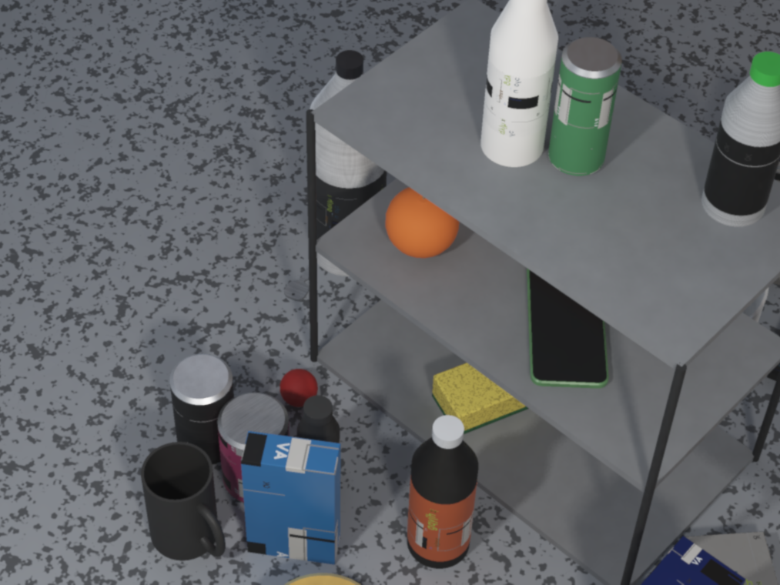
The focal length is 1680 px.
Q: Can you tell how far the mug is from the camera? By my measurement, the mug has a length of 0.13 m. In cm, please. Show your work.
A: Real span = 13.0 cm (from the question)
Edge pixels: (171, 442), (191, 559)
Apparent span = √((191 - 171)² + (559 - 442)²) = 119 px
Depth = focal length · real span / apparent span = 1680 · 13.0 / 119 = 183.5 cm
